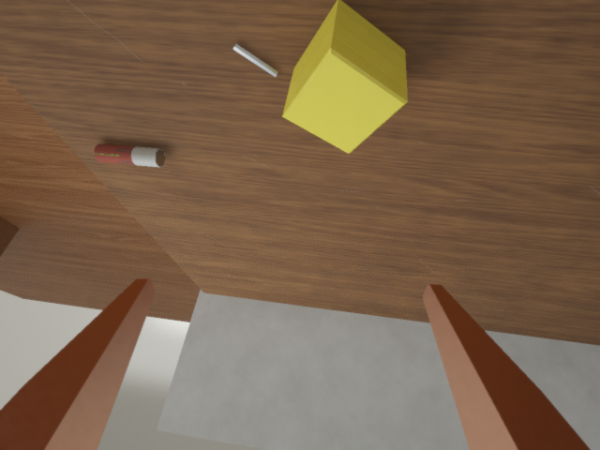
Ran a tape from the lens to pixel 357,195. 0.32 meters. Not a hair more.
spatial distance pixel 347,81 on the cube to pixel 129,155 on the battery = 0.229 meters
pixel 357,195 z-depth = 0.32 meters
